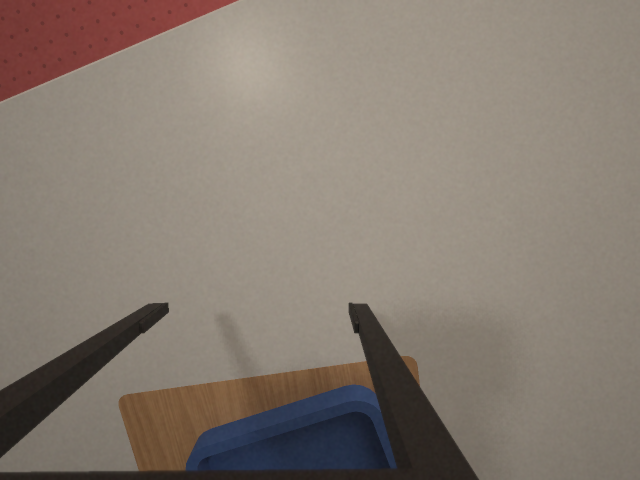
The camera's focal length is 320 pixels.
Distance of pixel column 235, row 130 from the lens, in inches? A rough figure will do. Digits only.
7
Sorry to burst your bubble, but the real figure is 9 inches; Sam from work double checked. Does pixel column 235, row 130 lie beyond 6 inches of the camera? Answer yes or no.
yes
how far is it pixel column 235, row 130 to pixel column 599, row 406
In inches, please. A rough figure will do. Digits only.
14
